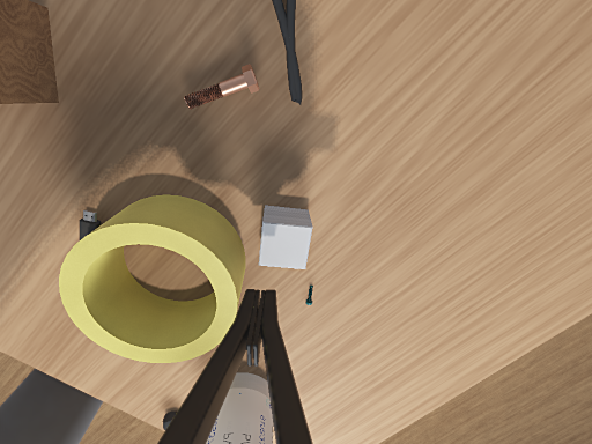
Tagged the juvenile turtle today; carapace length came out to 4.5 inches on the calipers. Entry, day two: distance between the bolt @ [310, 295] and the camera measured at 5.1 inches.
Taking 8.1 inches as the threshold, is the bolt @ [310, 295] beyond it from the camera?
no
